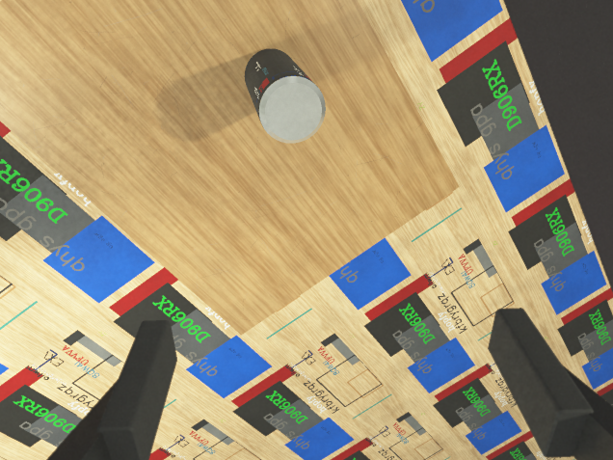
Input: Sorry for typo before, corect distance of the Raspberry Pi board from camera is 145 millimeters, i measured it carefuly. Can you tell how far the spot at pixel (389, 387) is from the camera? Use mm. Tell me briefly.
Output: Its depth is about 759 millimeters.
